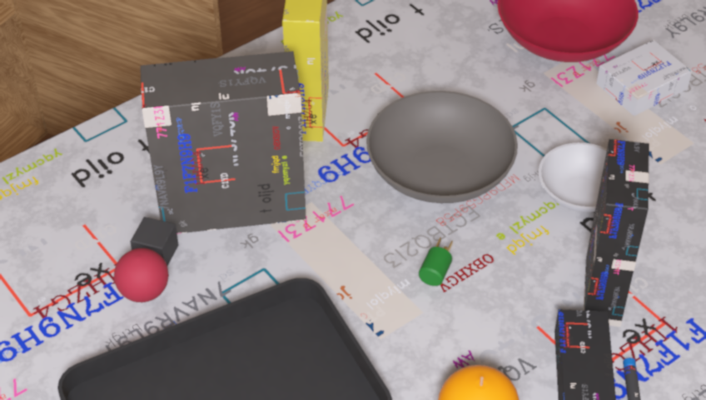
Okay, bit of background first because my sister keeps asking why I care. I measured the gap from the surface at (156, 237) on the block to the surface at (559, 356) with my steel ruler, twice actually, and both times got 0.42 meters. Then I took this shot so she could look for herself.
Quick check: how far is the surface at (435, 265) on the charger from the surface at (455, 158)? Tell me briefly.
It comes to 0.18 meters.
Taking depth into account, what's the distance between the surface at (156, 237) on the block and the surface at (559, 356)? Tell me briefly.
0.42 meters
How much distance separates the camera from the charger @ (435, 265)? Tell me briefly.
The camera is 1.34 meters from the charger @ (435, 265).
